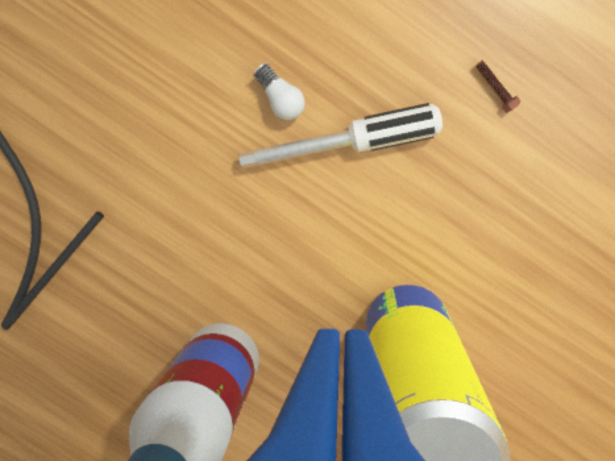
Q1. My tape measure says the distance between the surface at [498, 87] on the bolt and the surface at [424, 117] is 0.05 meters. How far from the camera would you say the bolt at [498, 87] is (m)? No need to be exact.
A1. 0.27 meters from the camera.

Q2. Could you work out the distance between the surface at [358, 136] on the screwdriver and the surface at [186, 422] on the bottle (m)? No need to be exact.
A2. I get 0.18 meters.

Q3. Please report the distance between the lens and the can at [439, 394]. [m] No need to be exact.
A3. It's 0.19 meters away.

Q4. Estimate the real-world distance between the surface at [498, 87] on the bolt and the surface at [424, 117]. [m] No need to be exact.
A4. It's 0.05 meters, as stated.

